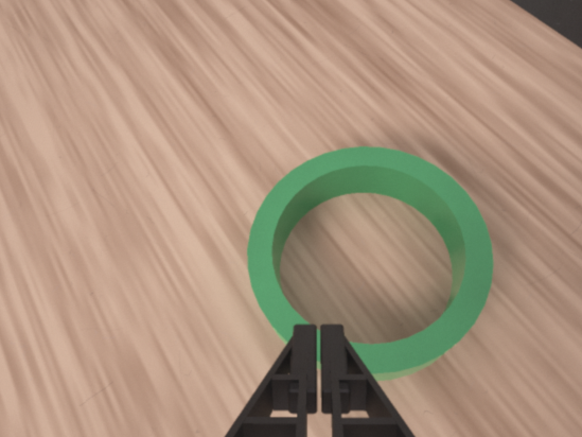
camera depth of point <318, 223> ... 0.207 m
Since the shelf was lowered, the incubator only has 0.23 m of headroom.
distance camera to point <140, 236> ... 0.215 m
